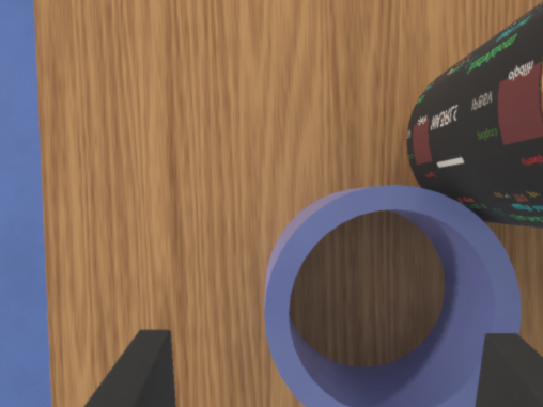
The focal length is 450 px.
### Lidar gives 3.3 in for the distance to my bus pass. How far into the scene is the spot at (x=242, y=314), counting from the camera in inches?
8.2 in

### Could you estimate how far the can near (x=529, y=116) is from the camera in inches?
4.3 in

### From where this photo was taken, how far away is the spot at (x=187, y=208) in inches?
8.2 in

